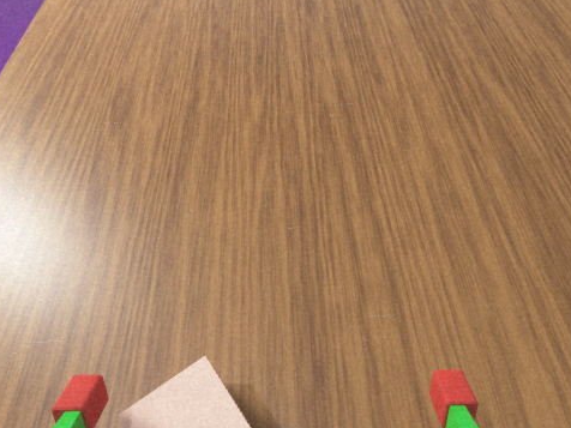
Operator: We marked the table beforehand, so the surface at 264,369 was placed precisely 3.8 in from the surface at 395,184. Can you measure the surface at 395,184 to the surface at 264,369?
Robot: 3.8 in
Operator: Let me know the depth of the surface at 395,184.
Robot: 7.4 in
